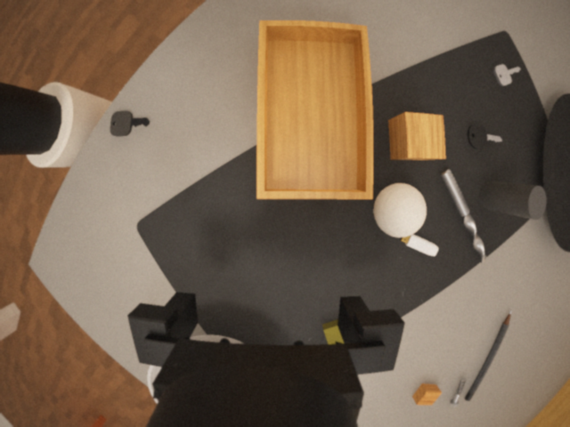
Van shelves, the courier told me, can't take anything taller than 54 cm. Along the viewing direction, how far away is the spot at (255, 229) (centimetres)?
approx. 22.6 cm
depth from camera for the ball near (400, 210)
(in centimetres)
approx. 18.3 cm
